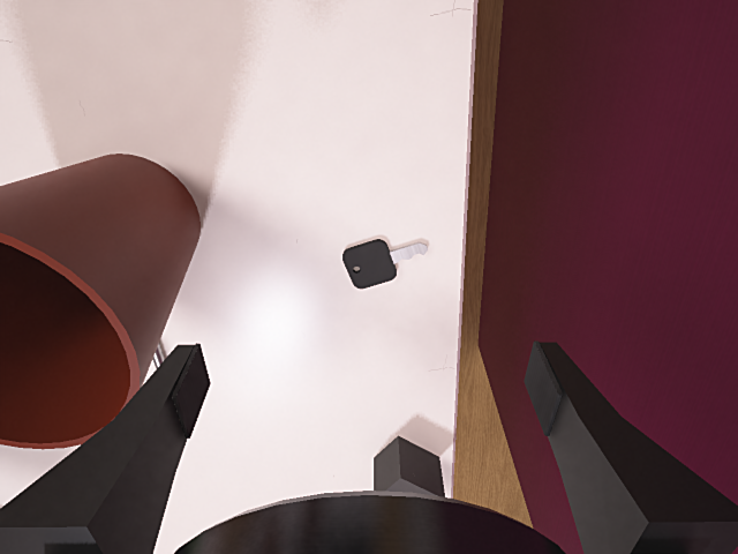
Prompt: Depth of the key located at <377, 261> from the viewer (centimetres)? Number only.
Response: 24.1

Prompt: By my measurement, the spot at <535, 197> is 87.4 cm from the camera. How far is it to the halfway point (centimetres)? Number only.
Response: 43.7

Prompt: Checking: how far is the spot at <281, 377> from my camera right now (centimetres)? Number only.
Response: 30.2

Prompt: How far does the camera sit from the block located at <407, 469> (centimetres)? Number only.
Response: 31

